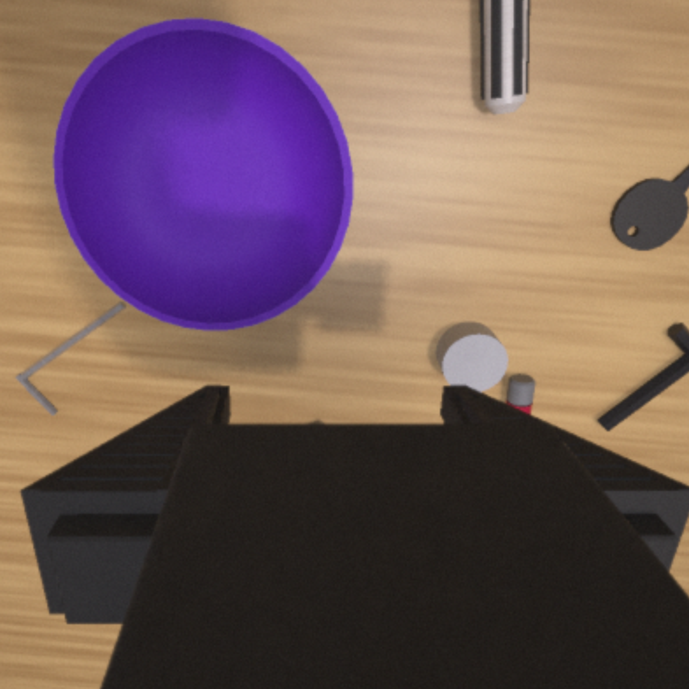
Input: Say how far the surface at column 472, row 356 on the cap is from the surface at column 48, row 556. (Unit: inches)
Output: ~6.6 inches
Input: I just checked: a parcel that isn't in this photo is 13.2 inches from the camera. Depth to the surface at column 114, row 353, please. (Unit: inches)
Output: ~9.1 inches
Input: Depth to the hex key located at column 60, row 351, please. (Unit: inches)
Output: ~8.9 inches
